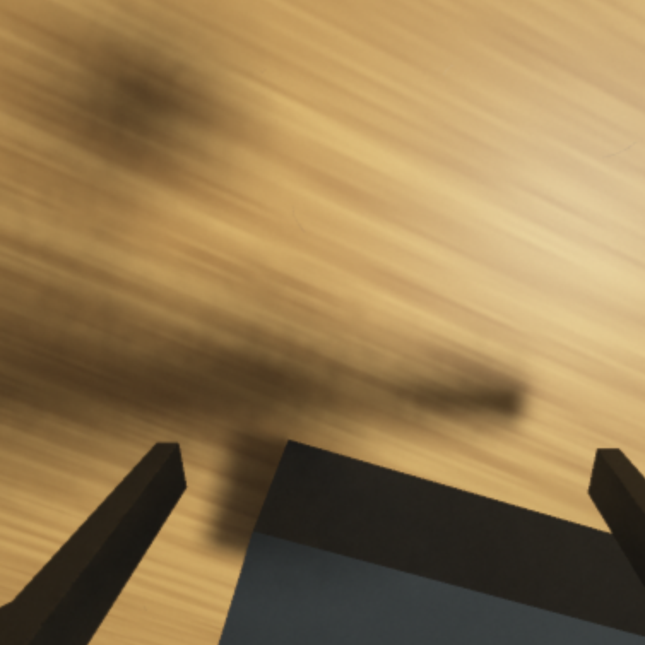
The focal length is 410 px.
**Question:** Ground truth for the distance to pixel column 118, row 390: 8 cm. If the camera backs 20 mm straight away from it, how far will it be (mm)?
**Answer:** That comes to 100 mm.

